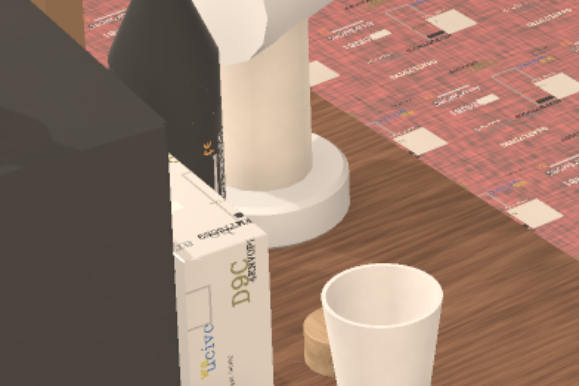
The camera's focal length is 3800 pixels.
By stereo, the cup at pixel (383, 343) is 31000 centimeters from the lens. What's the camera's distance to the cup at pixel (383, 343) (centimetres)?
About 247 centimeters, going by the photo. Is 31000 centimeters a typo?

